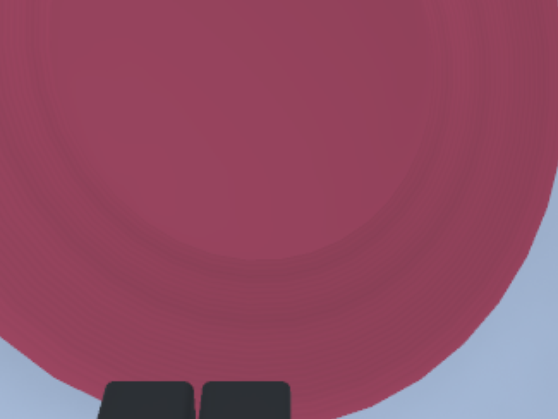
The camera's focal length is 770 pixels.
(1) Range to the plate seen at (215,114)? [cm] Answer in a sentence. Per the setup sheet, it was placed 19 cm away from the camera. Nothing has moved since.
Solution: It's 19 cm away.
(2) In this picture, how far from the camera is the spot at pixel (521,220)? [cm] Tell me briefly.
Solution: 21.9 cm from the camera.
